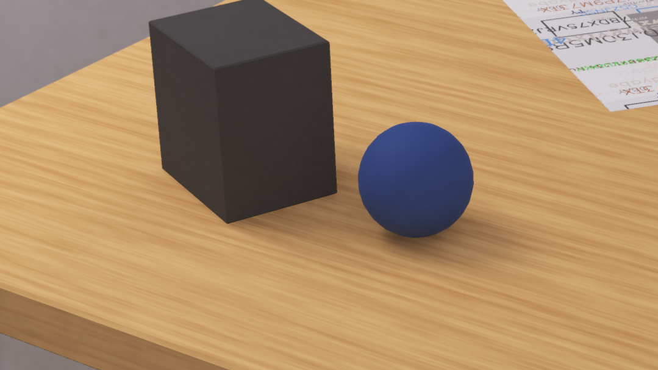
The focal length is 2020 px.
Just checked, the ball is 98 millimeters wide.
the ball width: 98 millimeters
